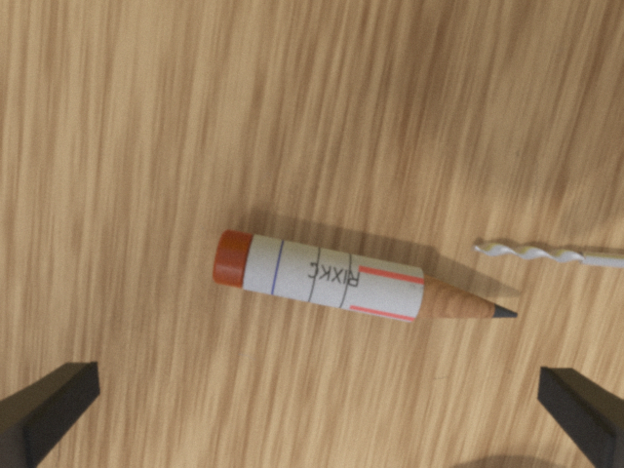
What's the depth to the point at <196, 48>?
About 150 millimeters
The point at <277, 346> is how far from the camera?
About 171 millimeters
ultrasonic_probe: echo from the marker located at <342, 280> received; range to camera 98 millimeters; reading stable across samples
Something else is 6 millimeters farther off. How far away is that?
104 millimeters
